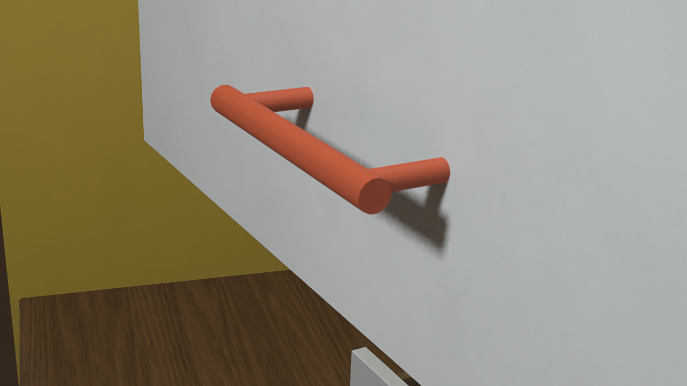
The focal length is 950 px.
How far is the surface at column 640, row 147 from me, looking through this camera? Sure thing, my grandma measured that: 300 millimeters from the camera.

300 millimeters.

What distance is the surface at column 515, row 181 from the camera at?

357 millimeters.

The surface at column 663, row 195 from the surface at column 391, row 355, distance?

198 millimeters.

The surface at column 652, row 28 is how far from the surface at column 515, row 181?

87 millimeters.

